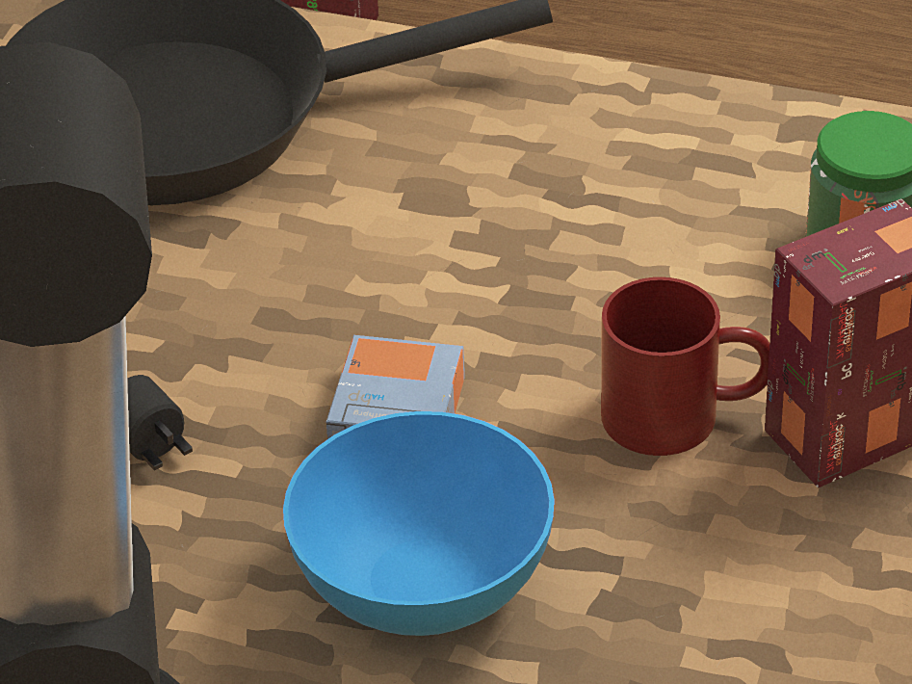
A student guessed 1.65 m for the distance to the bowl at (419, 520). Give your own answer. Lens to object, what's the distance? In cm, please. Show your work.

True size ≈ 15.9 cm
Edge pixels: (284, 523), (551, 523)
Size in the image = 551 − 284 = 267 px
Focal length ≈ 2780 px
Distance from the camera = focal length × true size ÷ size in the image = 2780 × 15.9 ÷ 267 = 165.6 cm
